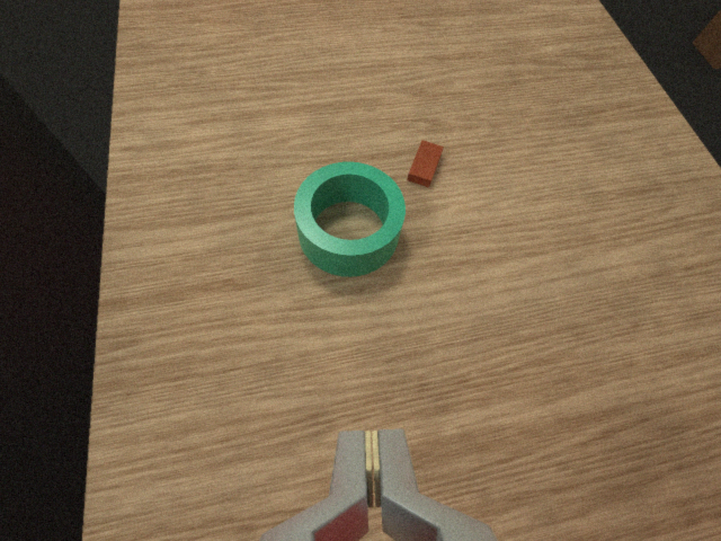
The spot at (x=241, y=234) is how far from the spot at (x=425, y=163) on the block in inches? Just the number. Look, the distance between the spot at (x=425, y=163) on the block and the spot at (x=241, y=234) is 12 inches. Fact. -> 12
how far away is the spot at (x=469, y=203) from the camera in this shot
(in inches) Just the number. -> 24.8
